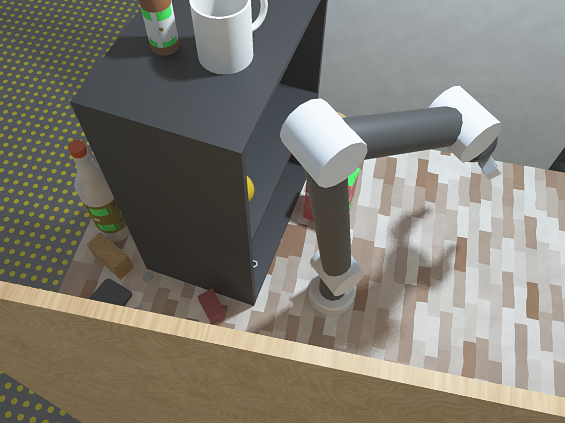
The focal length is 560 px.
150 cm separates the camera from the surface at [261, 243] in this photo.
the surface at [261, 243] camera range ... 150 cm
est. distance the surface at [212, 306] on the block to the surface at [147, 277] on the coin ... 20.2 cm
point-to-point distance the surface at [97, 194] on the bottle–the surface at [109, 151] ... 34 cm
